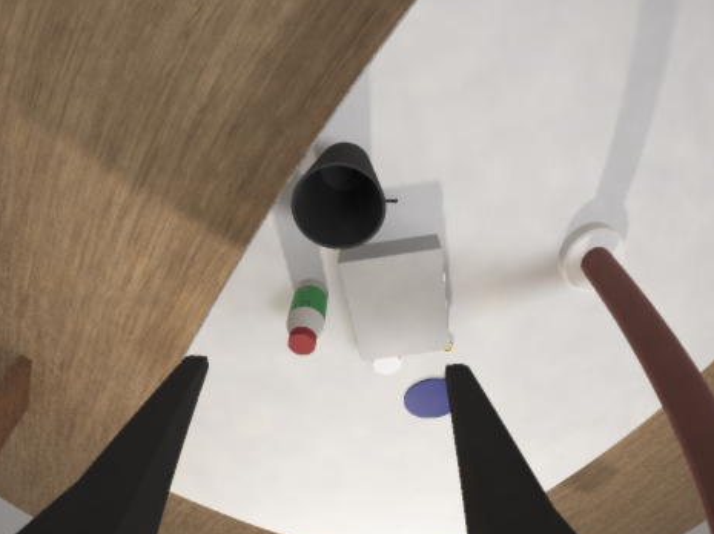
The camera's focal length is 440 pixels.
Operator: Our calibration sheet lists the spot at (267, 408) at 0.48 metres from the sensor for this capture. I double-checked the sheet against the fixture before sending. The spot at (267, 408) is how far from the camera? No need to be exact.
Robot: The range from the camera to the spot at (267, 408) is 0.48 metres.
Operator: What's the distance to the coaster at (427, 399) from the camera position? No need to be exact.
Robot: The scene depth at the coaster at (427, 399) is 0.46 metres.
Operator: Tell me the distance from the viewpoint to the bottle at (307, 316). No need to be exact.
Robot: Measured from the camera, the bottle at (307, 316) is 0.34 metres away.
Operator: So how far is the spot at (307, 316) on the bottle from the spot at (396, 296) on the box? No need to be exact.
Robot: As the crow flies, the spot at (307, 316) on the bottle to the spot at (396, 296) on the box is 0.08 metres.
